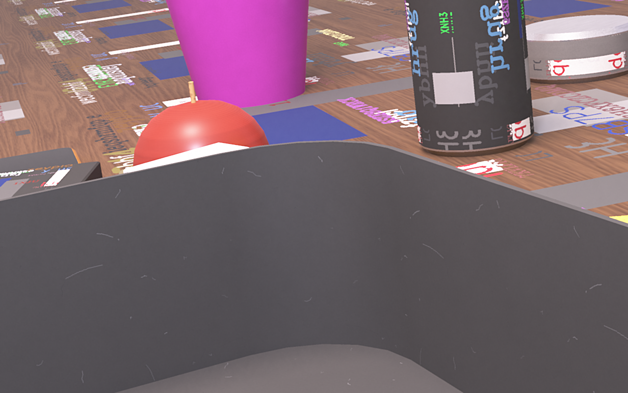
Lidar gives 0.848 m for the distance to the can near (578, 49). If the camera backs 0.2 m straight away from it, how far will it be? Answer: 1.048 m
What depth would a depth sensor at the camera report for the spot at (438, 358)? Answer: 0.407 m
